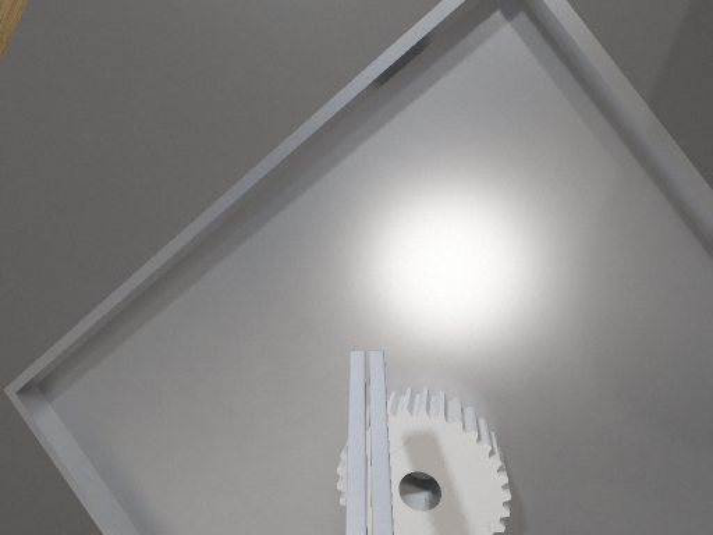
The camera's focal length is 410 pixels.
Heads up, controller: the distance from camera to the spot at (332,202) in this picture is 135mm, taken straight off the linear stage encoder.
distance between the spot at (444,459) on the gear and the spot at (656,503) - 67mm
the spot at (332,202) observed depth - 135mm
